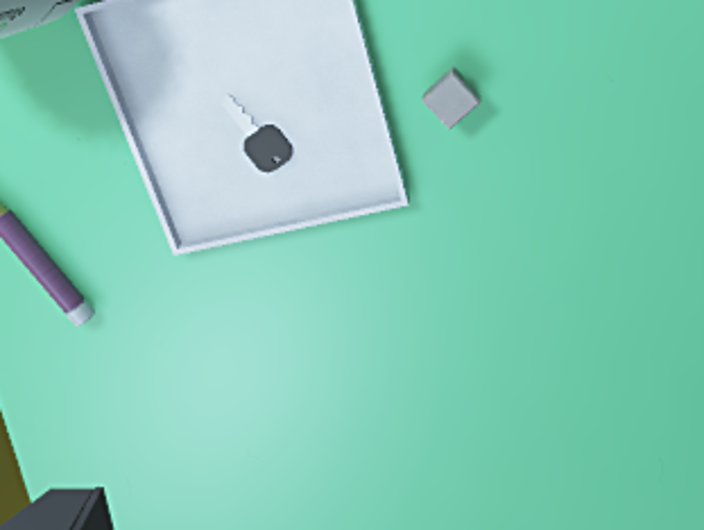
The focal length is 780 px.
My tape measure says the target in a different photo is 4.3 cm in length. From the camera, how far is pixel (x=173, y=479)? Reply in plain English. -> Pixel (x=173, y=479) sits 54.4 cm from the camera.
